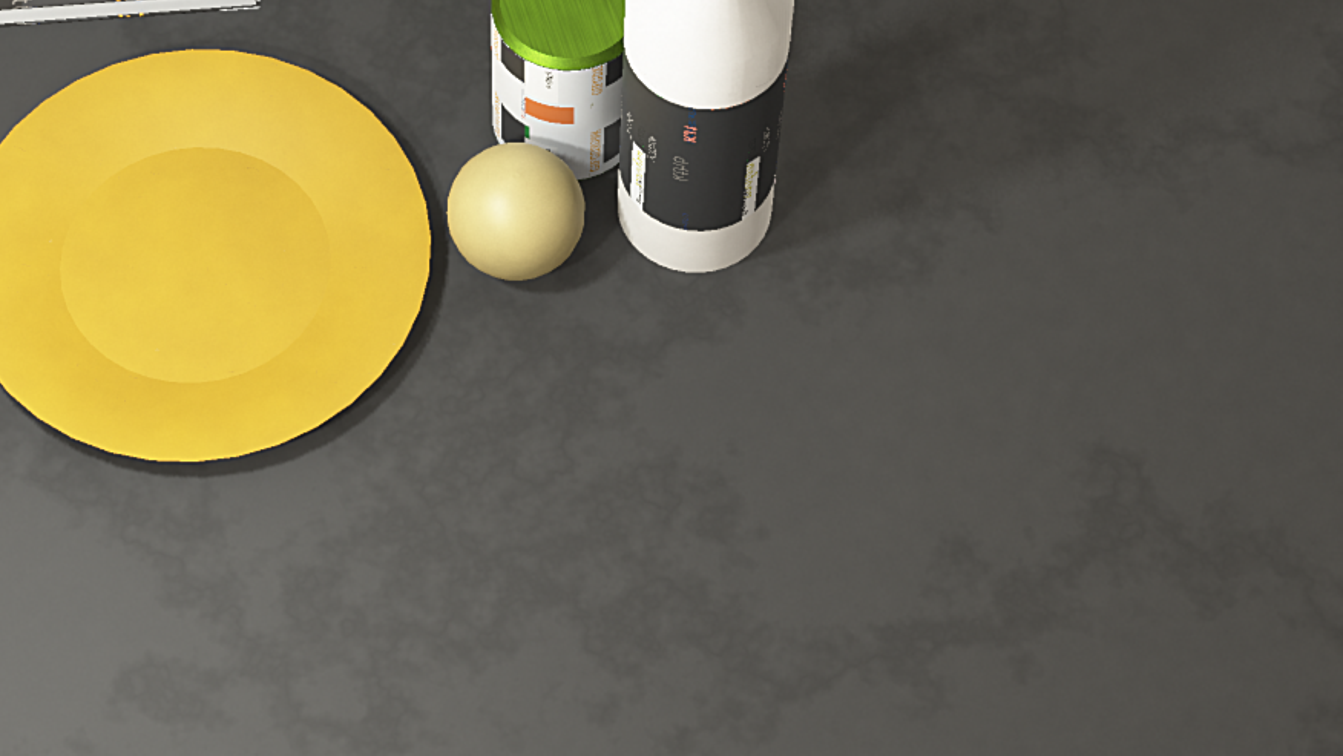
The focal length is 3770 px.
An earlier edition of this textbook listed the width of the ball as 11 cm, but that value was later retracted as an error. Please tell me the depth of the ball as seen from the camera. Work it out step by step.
True size ≈ 6.5 cm
Edges: (448, 211), (583, 211)
Size in pixels = 583 − 448 = 135 px
Distance from the camera = focal length × true size ÷ size in pixels = 3770 × 6.5 ÷ 135 = 181.5 cm
